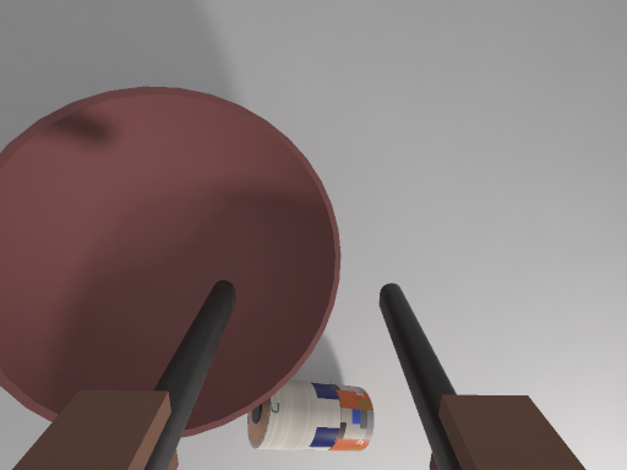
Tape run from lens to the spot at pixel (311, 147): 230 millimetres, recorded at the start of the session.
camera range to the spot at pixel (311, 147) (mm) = 230
